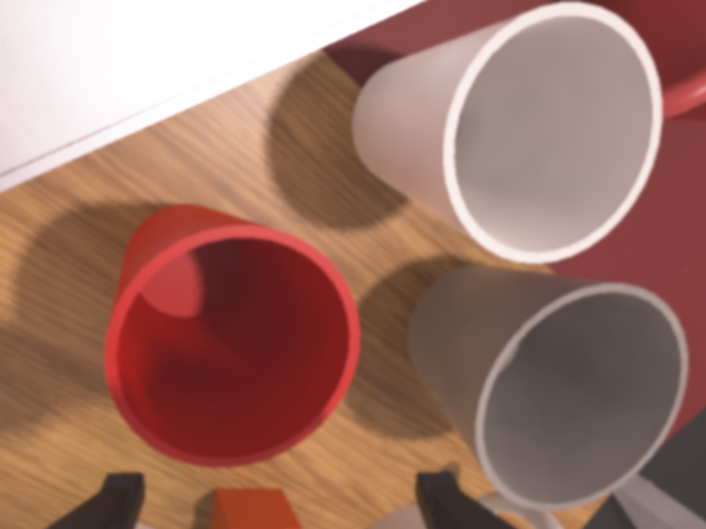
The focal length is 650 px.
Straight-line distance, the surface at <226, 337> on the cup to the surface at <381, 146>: 90 millimetres.
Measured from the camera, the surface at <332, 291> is 183 millimetres away.
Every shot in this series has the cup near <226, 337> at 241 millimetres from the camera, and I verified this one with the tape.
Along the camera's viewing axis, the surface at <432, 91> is 196 millimetres out.
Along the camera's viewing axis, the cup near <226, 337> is 241 millimetres out.
